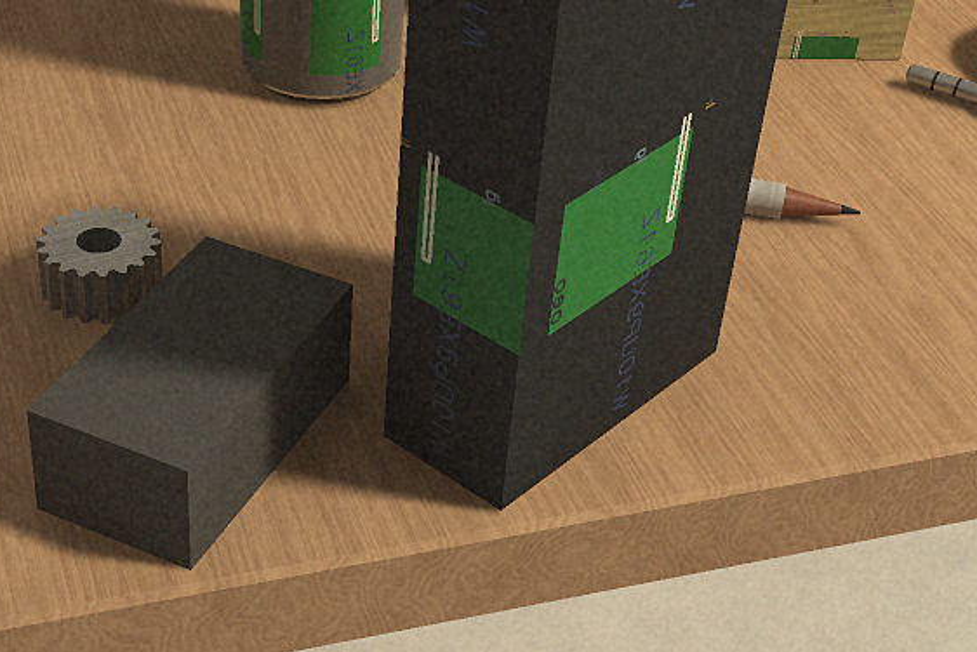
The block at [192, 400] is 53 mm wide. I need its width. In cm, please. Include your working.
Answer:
True span ~ 5.3 cm (as stated)
Answer: 5.3 cm
